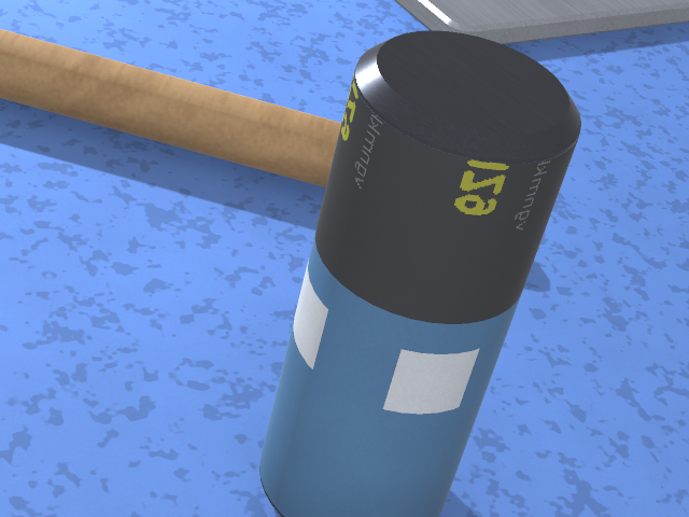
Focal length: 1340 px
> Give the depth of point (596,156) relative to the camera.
About 56.6 centimetres.
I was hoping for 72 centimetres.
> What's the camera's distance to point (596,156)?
Around 56.6 centimetres.
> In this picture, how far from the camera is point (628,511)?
Looks like 39.7 centimetres.
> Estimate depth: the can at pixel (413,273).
It's about 30.2 centimetres away.
